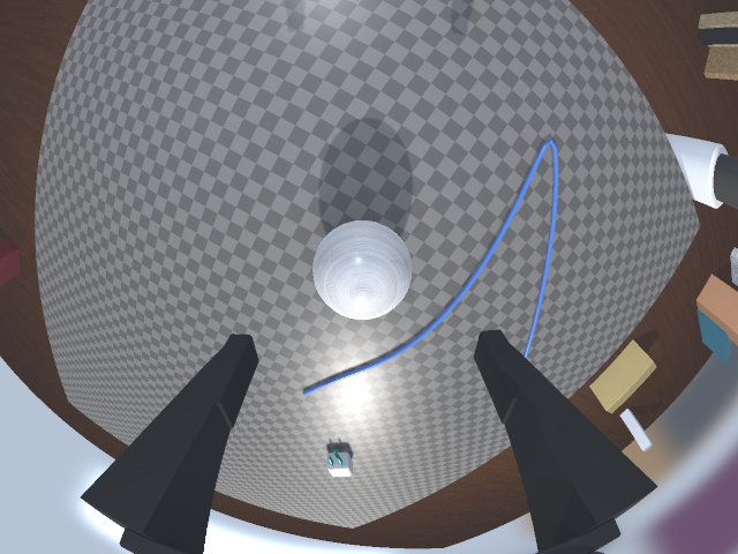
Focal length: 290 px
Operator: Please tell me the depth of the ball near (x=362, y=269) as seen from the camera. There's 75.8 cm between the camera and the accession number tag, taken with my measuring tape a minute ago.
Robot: Approximately 16.3 cm.
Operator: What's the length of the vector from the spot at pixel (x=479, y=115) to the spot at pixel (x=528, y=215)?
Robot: Approximately 9.1 cm.
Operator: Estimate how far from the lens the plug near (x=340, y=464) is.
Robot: Approximately 33.6 cm.
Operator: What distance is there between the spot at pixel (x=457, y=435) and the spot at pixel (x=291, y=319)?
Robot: Approximately 27.7 cm.
